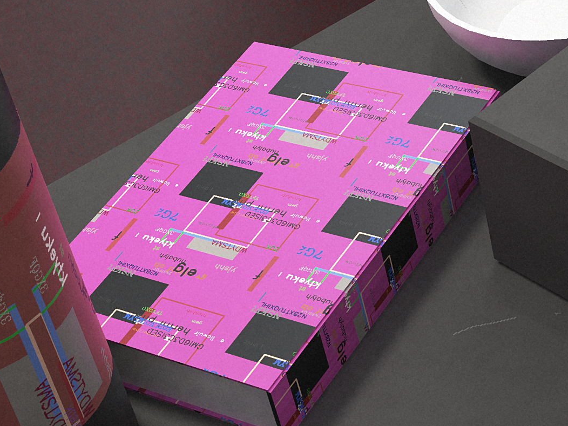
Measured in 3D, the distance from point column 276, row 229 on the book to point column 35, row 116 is 164 centimetres.
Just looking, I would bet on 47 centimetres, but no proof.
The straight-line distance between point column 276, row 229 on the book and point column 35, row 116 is 164 centimetres.
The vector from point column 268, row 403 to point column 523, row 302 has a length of 11 centimetres.
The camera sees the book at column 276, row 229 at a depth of 71 centimetres.
